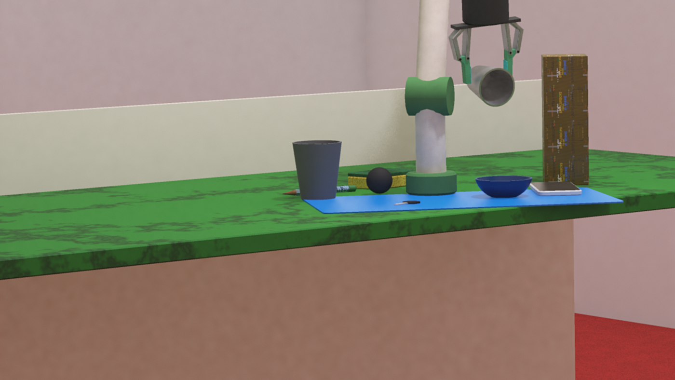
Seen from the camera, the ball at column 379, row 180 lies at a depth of 4.06 m.
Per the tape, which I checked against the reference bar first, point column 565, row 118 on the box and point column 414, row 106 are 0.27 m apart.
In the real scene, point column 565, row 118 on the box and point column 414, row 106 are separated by 0.27 m, point to point.
